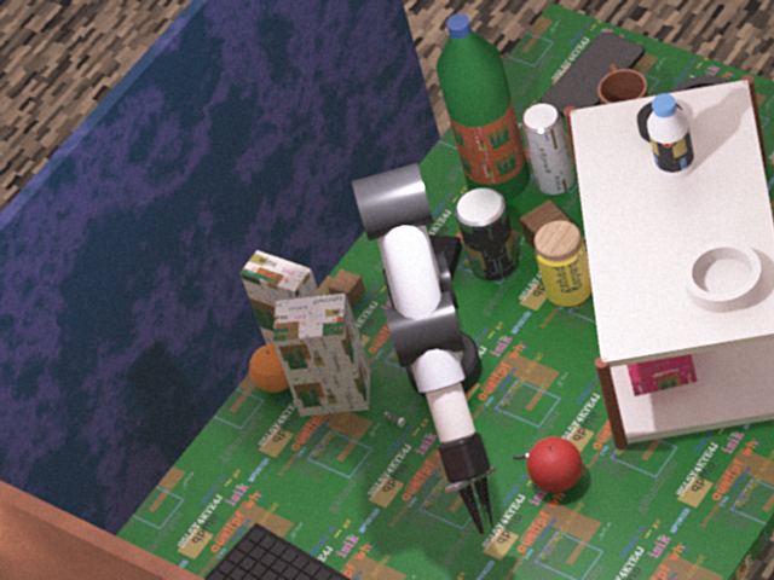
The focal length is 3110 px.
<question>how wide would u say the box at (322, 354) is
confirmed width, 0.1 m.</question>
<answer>0.1 m.</answer>
